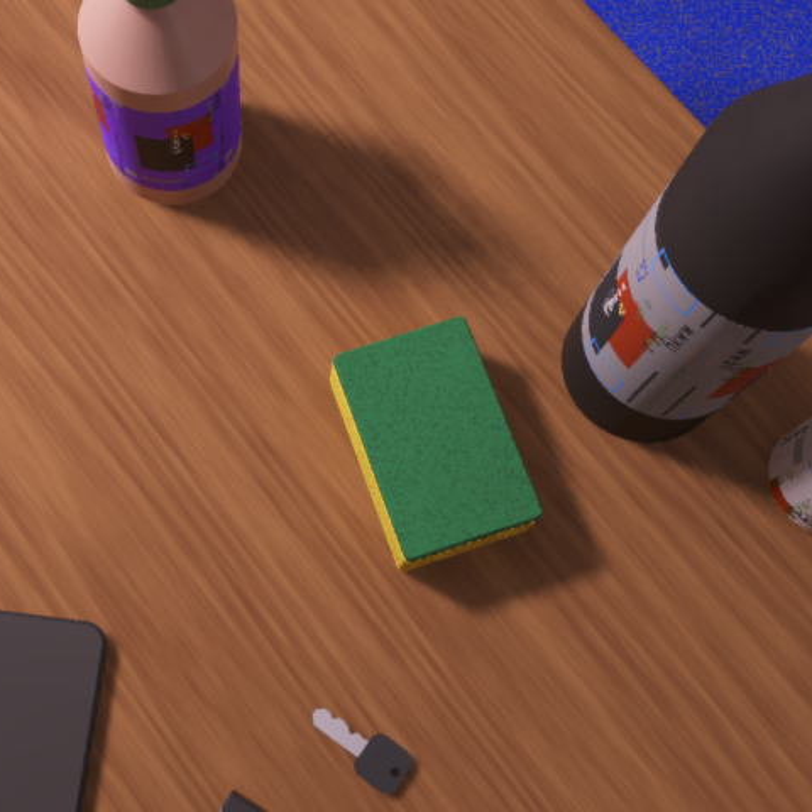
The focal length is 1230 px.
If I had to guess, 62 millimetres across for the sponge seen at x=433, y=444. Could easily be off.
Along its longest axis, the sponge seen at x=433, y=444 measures 100 millimetres.
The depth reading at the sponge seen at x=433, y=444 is 537 millimetres.
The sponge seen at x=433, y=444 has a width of 66 millimetres.
